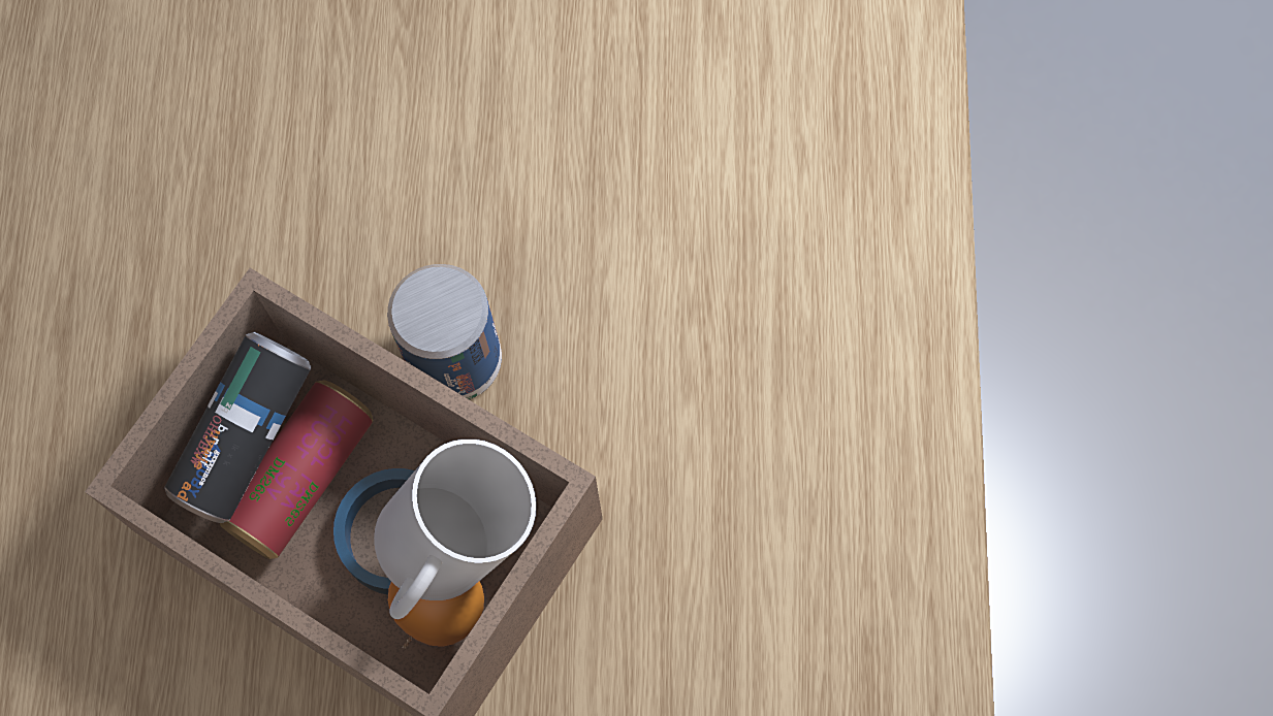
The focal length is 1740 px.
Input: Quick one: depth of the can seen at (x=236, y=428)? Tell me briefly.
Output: Approximately 1.24 meters.
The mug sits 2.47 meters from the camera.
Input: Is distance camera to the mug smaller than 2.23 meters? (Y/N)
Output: N
